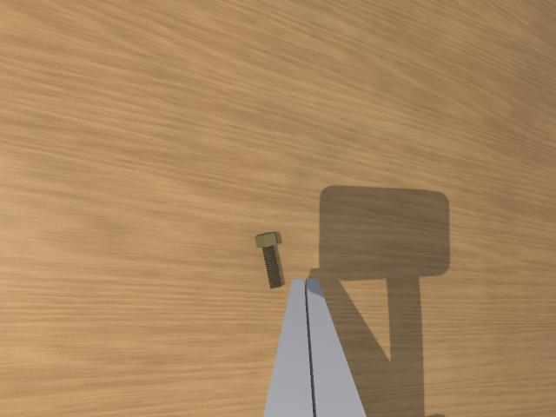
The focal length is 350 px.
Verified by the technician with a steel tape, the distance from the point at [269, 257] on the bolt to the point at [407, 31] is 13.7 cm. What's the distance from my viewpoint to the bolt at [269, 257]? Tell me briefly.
13.3 cm.
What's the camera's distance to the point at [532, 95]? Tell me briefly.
It's 21.9 cm away.
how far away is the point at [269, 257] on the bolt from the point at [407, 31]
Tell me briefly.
13.7 cm
